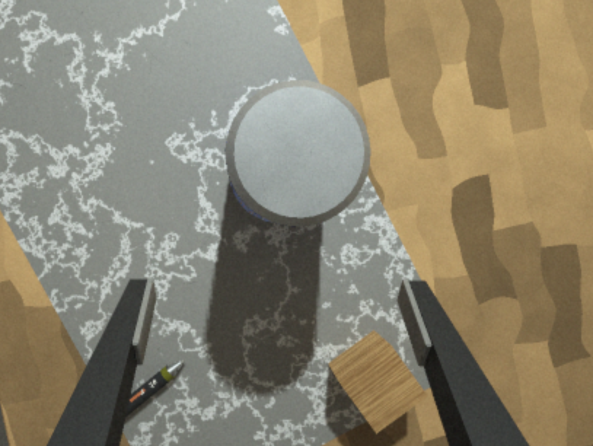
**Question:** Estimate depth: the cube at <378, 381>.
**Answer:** Its depth is about 0.31 meters.

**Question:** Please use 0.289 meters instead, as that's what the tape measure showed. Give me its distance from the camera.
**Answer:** The answer is 0.289 meters.

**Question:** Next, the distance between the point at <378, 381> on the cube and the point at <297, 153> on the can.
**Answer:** 0.154 meters

